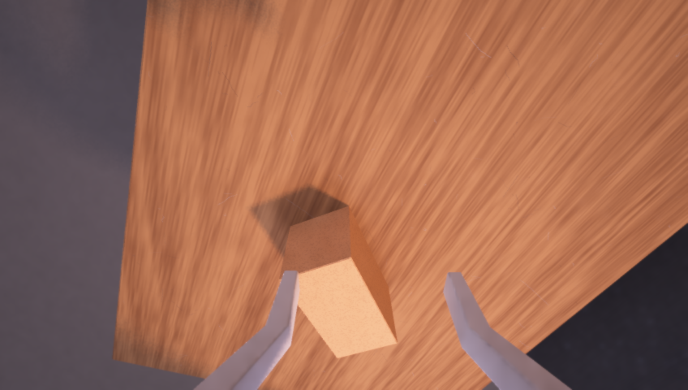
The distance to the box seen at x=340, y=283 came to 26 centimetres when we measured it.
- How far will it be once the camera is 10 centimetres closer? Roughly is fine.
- 16 centimetres
